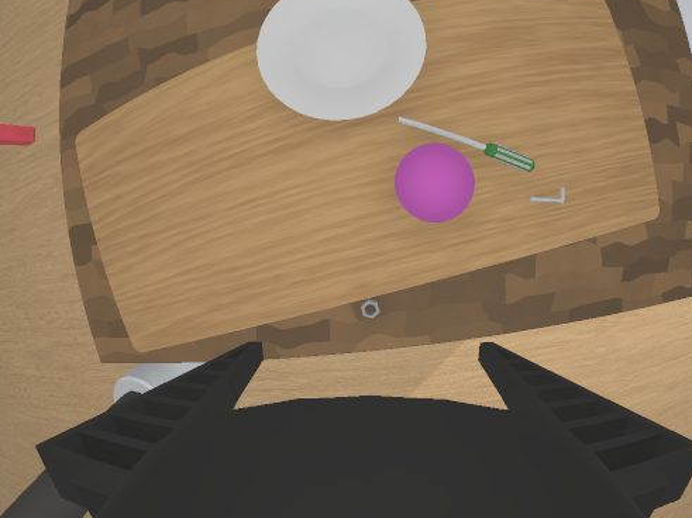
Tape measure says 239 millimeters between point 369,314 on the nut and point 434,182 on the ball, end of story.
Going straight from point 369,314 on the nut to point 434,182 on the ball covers 239 millimeters.
